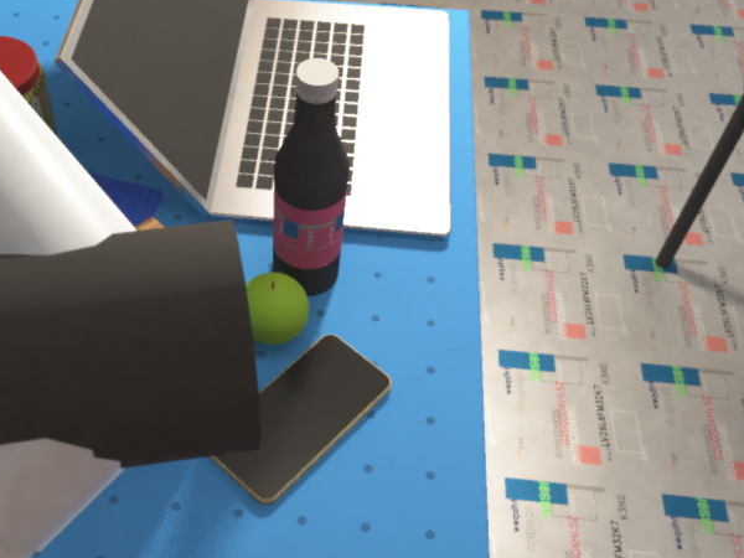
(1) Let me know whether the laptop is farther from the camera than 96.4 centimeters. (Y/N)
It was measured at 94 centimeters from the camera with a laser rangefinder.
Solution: N
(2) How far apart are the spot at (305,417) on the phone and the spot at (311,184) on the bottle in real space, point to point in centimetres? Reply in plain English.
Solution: I get 17.6 centimeters.
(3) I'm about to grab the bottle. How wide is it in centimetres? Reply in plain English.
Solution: 5.4 centimeters wide.
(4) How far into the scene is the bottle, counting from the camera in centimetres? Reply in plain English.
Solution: The depth is 68 centimeters.
